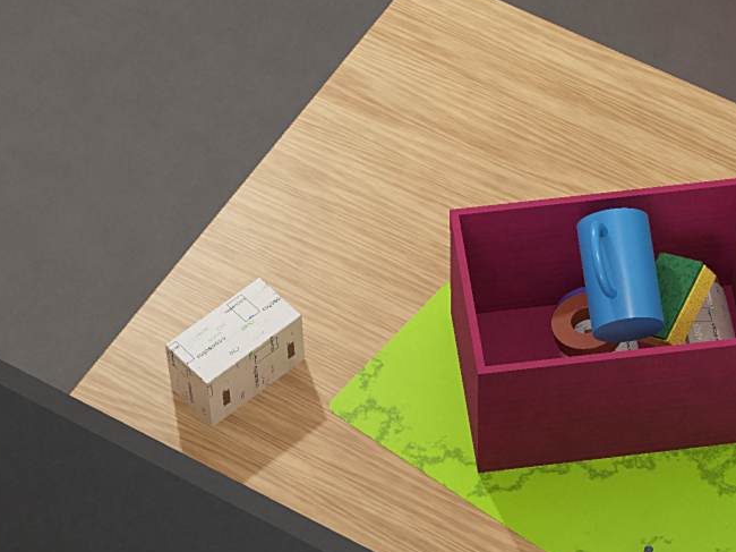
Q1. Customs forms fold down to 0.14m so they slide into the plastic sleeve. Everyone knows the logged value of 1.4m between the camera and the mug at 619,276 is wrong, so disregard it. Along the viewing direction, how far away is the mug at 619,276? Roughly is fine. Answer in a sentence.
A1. It's 2.7m away.

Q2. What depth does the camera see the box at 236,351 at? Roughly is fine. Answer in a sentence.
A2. That's 2.8m.

